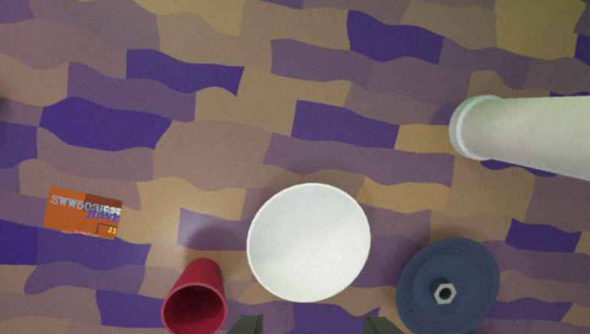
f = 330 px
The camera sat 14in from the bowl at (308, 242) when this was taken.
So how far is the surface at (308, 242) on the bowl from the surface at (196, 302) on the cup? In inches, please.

5.1

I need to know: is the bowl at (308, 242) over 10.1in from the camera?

Yes.

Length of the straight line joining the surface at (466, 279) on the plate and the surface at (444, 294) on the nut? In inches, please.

1.3

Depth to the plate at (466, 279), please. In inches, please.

15.6

